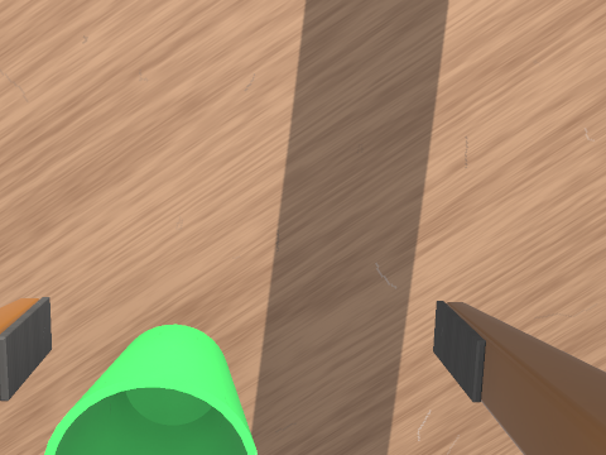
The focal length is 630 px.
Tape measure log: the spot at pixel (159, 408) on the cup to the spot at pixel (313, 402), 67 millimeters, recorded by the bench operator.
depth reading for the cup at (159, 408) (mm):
266
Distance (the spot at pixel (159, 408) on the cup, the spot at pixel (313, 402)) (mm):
67
